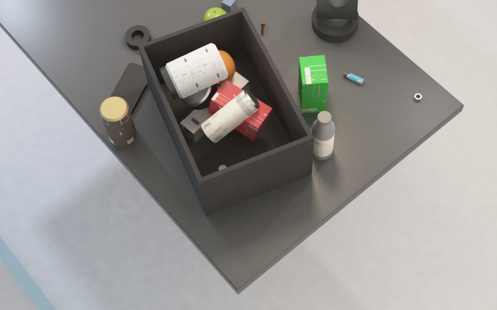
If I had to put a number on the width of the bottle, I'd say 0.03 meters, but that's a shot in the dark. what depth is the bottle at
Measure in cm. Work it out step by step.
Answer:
Real size ≈ 4.6 cm
Edge pixels: (313, 135), (334, 135)
Apparent size = 334 - 313 = 21 px
Focal length ≈ 840 px
Distance from the camera = focal length × real size / apparent size = 840 × 4.6 / 21 = 184.0 cm
